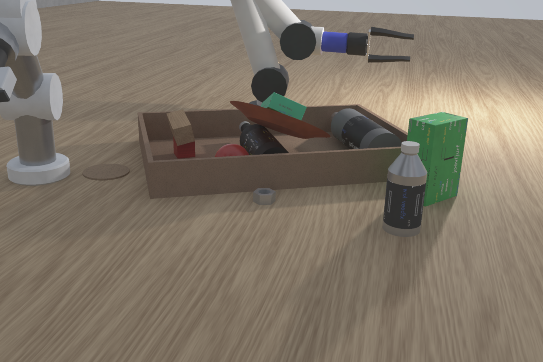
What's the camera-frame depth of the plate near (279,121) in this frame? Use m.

1.28 m

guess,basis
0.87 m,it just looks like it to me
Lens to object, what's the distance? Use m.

1.28 m

